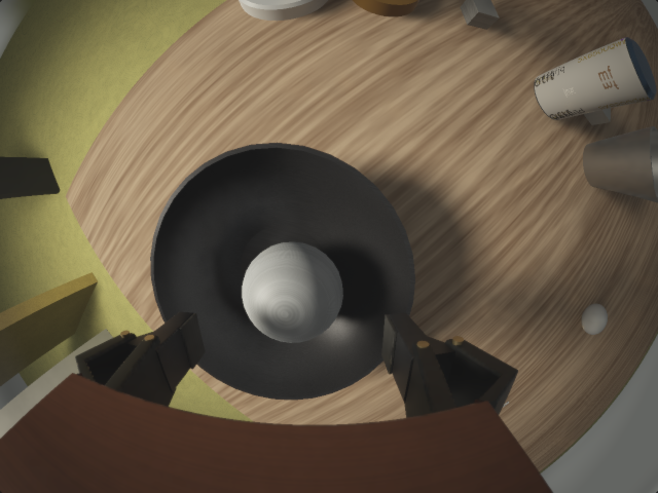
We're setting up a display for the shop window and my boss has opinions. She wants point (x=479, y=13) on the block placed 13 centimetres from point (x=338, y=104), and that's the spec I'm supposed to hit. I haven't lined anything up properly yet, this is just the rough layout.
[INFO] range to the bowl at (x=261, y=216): 19 centimetres
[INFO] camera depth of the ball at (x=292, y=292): 13 centimetres
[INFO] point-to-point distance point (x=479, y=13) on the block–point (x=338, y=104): 18 centimetres
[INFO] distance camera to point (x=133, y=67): 76 centimetres
